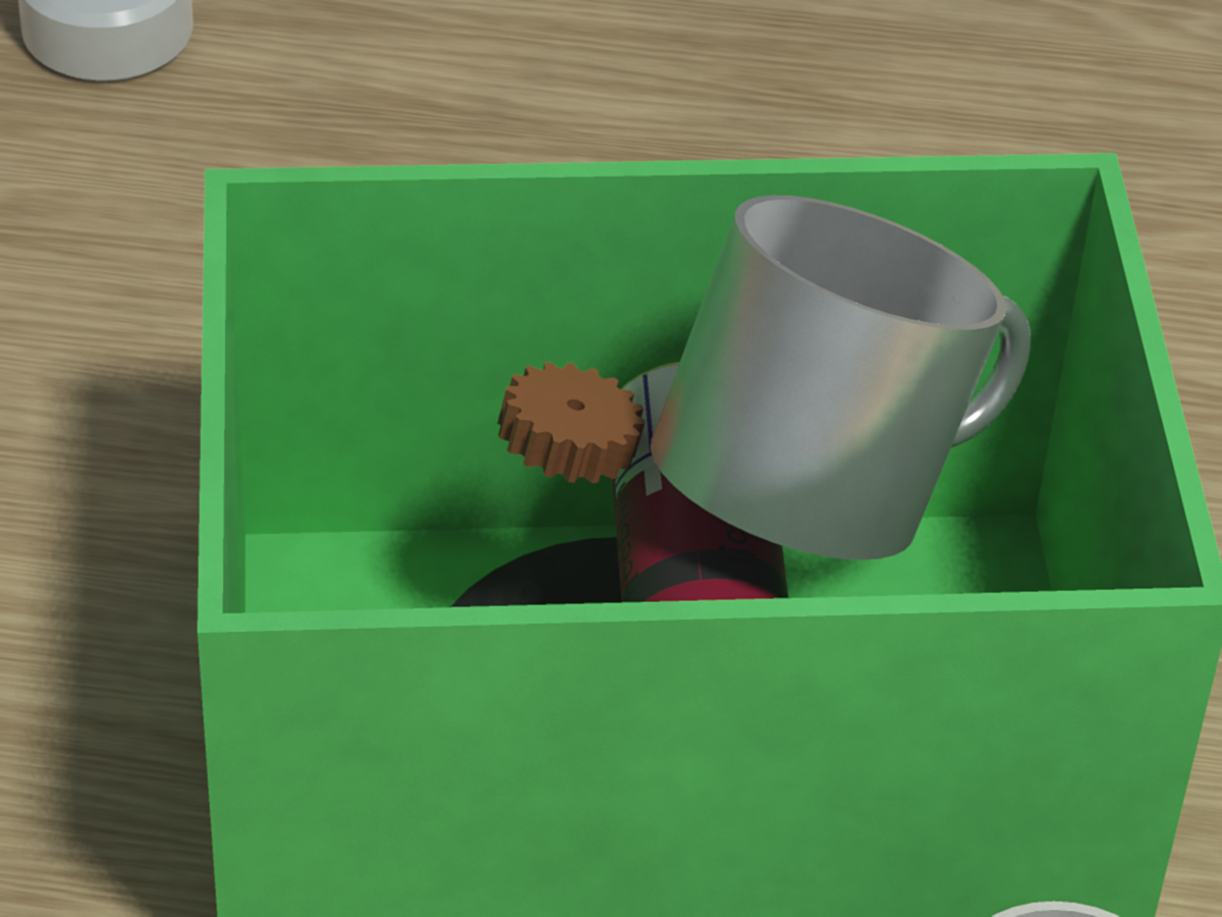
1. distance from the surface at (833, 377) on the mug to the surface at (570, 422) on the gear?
11 centimetres
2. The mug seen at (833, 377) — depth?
104 centimetres
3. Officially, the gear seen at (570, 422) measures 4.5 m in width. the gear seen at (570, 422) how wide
4.5 m can't be right. It looks like about 4.5 centimetres.
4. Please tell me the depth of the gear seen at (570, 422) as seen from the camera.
111.5 centimetres
